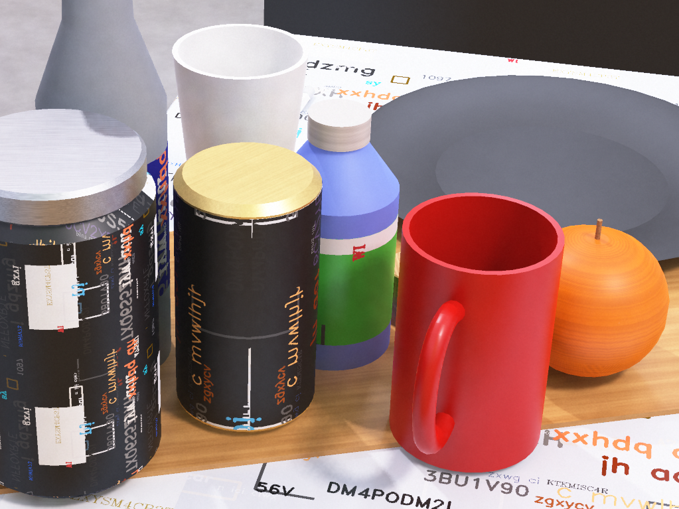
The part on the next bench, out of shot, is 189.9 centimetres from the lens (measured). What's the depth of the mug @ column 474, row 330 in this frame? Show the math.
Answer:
Real size ≈ 6.9 cm
Endpoints: (395, 322), (551, 342)
Size in the image = √((551 − 395)² + (342 − 322)²) = 157 px
Focal length ≈ 1560 px
Depth = focal length × real size / size in the image = 1560 × 6.9 / 157 = 68.6 cm
